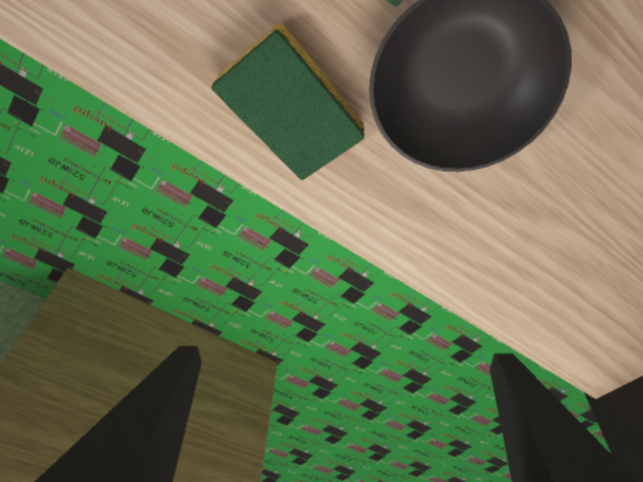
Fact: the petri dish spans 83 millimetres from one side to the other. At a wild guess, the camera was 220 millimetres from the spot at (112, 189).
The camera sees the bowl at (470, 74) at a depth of 333 millimetres.
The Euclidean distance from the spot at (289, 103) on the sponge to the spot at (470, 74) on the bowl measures 135 millimetres.
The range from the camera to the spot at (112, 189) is 1215 millimetres.
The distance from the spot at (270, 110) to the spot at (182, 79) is 73 millimetres.
